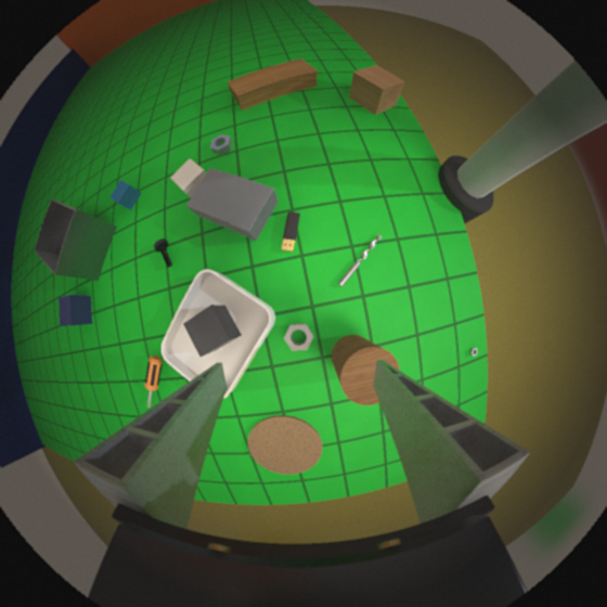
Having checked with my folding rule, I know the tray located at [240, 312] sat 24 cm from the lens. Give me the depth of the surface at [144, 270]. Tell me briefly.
The distance from the camera to the surface at [144, 270] is 24.9 cm.
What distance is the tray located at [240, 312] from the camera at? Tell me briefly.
The z-distance from the camera to the tray located at [240, 312] is 24 cm.
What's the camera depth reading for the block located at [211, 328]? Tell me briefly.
The distance from the camera to the block located at [211, 328] is 20.3 cm.
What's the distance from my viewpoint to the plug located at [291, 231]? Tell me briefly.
The range from the camera to the plug located at [291, 231] is 23.4 cm.
